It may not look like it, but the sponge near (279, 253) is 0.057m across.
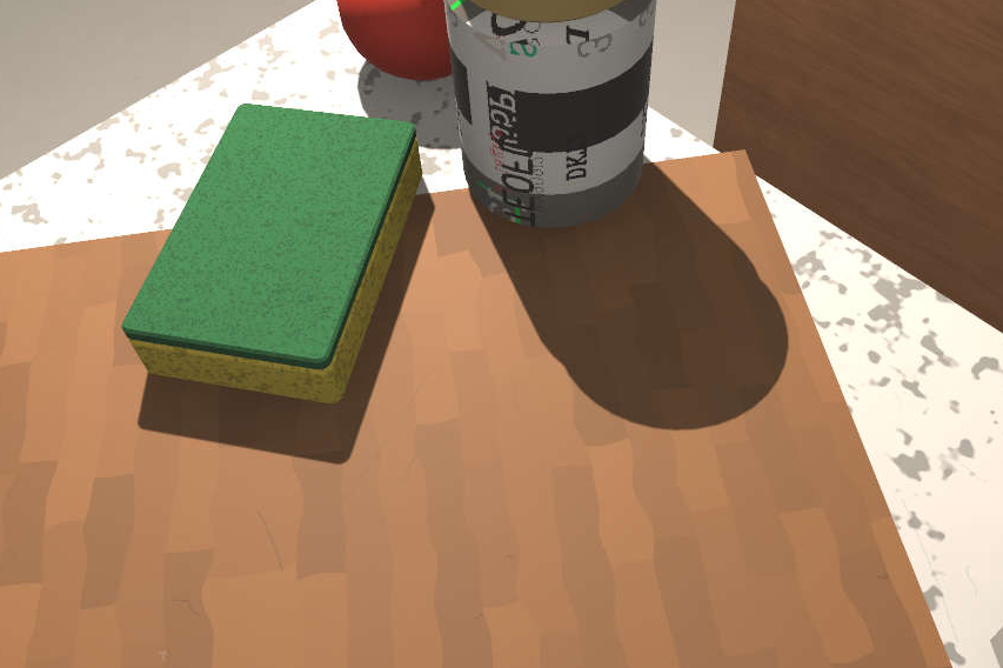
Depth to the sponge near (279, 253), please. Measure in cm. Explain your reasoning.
True span = 5.7 cm (your figure)
Endpoints: (181, 212), (382, 284)
Apparent span = √((382 − 181)² + (284 − 212)²) = 214 px
Focal length ≈ 1020 px
Distance from the camera = focal length × true span / apparent span = 1020 × 5.7 / 214 = 27.2 cm
